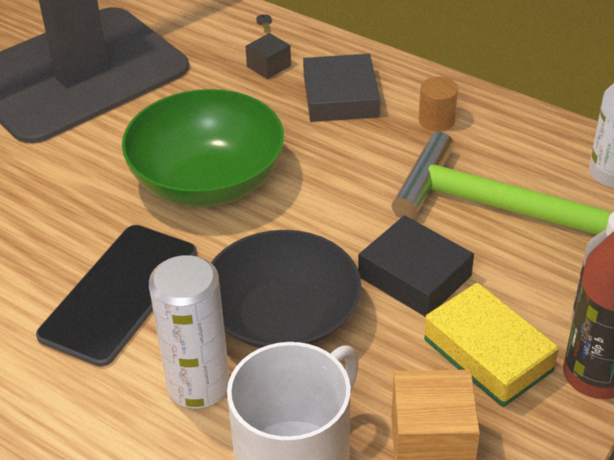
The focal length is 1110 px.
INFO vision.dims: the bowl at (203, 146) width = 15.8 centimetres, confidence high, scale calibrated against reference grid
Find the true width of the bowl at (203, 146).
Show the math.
Actual size ≈ 15.8 cm (given)
Answer: 15.8 cm
